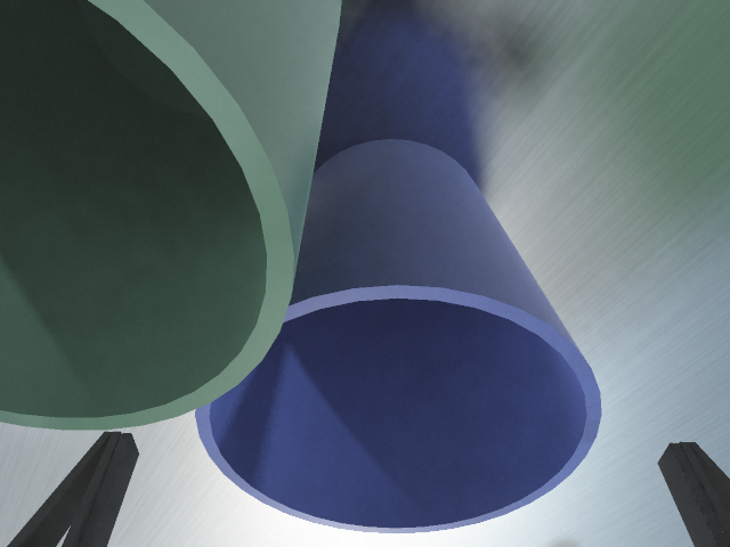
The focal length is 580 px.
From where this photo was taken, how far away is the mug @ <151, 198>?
128 mm
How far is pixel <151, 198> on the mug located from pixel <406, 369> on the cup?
94 mm
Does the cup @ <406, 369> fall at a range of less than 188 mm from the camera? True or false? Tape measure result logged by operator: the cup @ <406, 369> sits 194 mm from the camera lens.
false
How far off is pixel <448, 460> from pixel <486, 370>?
29 mm
